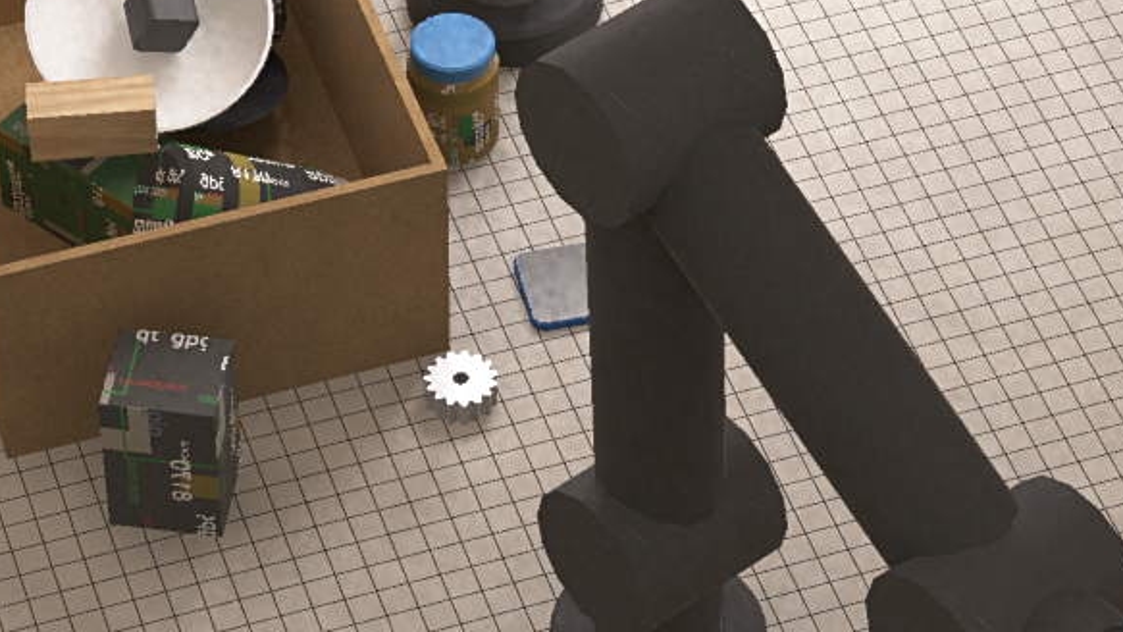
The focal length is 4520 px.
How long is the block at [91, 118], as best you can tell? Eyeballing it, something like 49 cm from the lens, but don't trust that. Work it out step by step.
Distance from the camera ≈ 292.5 cm
Edges: (27, 122), (154, 113)
Size in pixels = √((154 - 27)² + (122 - 113)²) = 127 px
True size = distance from the camera × size in pixels / focal length = 292.5 × 127 / 4520 = 8.2 cm
